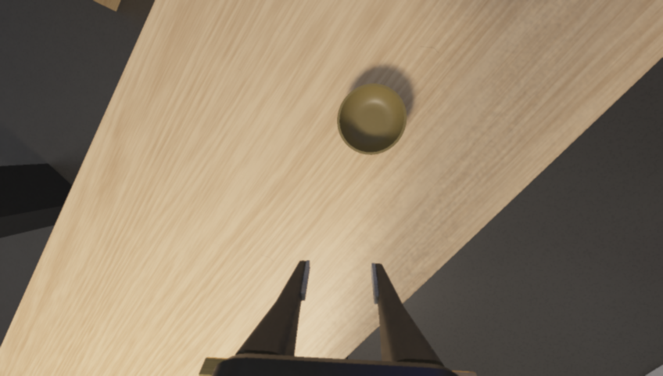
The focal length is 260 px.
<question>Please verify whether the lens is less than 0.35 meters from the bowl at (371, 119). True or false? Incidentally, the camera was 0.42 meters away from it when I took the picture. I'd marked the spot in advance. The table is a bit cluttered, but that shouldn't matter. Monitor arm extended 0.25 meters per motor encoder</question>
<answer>false</answer>
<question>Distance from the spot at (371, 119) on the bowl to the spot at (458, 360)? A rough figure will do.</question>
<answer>1.55 meters</answer>
